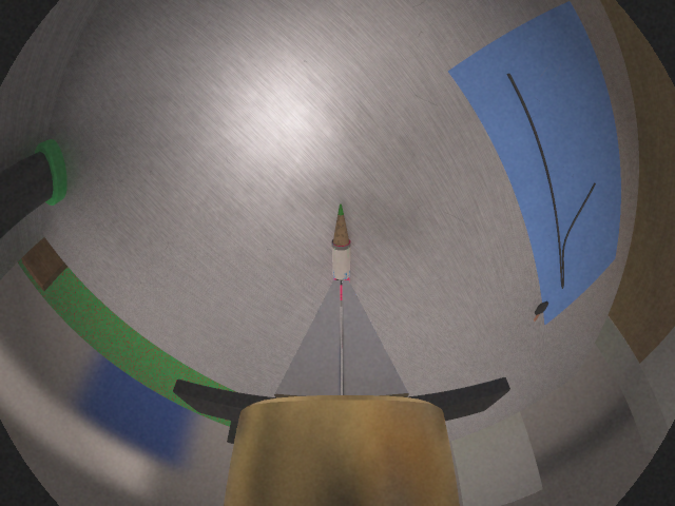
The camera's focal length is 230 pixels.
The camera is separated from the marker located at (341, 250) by 18.6 centimeters.
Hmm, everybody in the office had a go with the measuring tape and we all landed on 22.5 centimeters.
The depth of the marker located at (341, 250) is 22.5 centimeters.
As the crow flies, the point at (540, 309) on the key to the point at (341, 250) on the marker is 41.6 centimeters.
